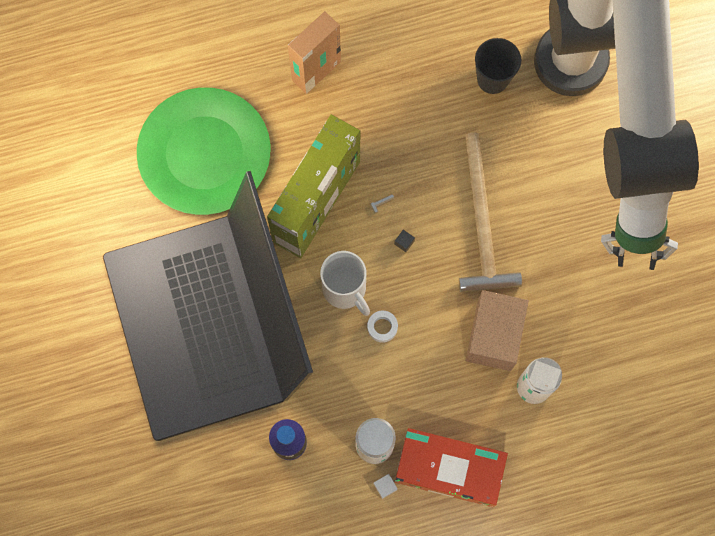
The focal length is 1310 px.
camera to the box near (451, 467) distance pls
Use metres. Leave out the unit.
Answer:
2.21
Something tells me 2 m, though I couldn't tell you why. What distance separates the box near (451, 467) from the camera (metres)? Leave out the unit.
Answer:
2.21
